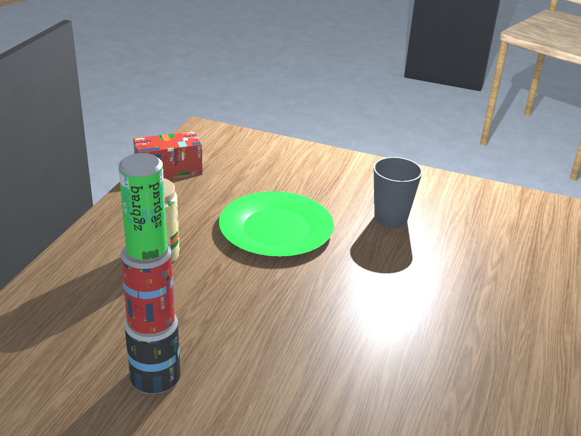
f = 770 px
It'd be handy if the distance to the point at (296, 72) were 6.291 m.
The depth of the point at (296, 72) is 3.628 m.
